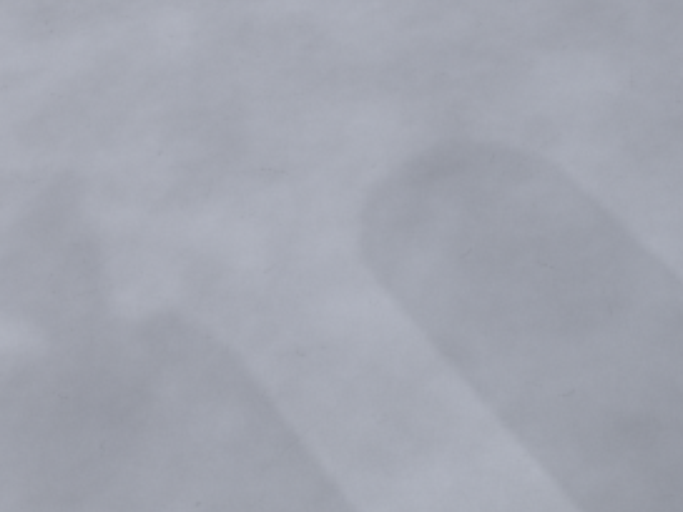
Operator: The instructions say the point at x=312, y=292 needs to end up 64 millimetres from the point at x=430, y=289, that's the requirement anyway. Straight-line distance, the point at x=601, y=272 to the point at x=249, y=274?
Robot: 124 millimetres
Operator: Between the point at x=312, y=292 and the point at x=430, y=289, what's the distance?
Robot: 42 millimetres
